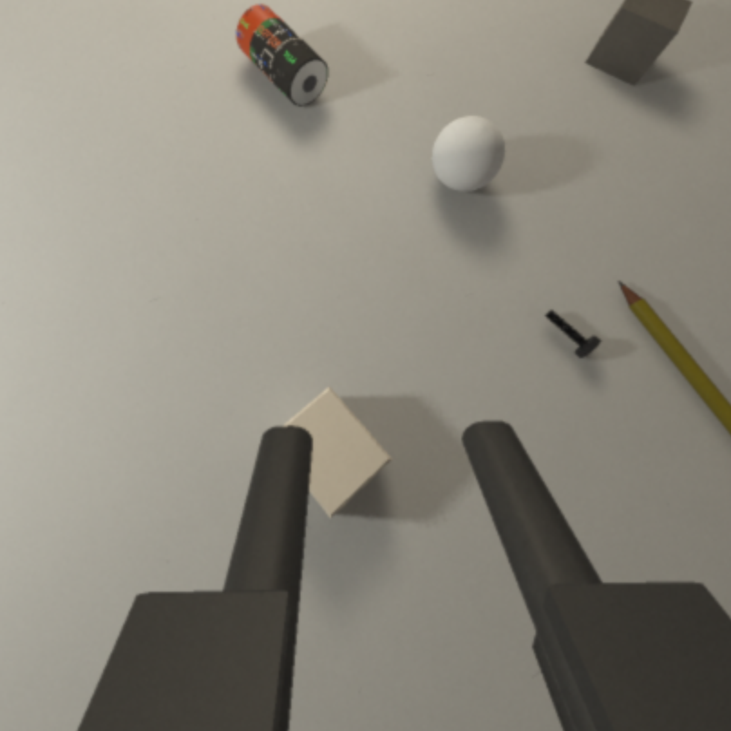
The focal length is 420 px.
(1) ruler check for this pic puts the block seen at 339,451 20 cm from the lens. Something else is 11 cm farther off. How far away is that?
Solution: 31 cm
